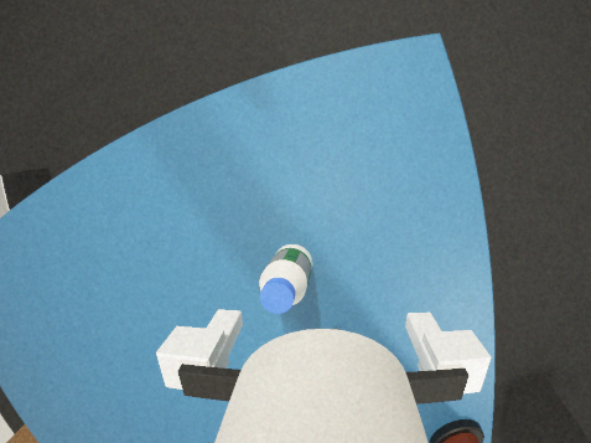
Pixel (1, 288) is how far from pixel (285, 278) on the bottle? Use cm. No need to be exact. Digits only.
65
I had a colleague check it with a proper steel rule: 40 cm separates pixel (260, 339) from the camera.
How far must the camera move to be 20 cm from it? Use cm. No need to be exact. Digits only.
20
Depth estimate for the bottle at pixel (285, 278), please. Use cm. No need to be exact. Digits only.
29
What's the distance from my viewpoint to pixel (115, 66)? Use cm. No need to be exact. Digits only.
130
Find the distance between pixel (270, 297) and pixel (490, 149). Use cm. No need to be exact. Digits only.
124
